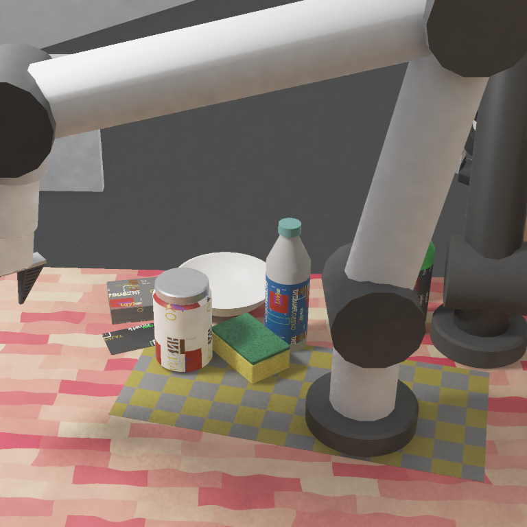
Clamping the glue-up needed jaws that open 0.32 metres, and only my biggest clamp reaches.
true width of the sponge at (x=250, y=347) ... 0.07 metres
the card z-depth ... 1.41 metres
